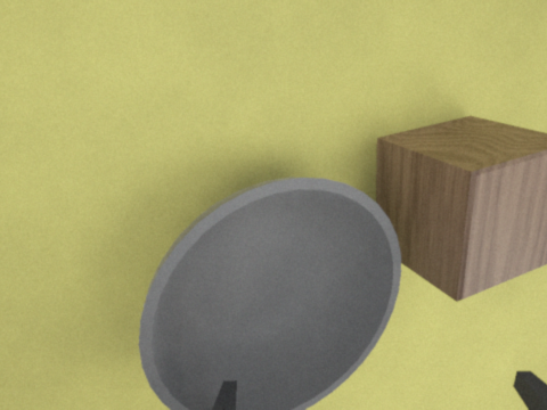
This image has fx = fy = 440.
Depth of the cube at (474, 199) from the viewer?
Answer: 11.5 cm from the camera.
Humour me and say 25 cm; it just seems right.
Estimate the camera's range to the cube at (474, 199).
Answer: Roughly 11.5 cm from the viewpoint.
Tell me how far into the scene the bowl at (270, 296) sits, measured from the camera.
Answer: Close to 14.6 cm.
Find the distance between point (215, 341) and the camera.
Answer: Its depth is about 14 cm.
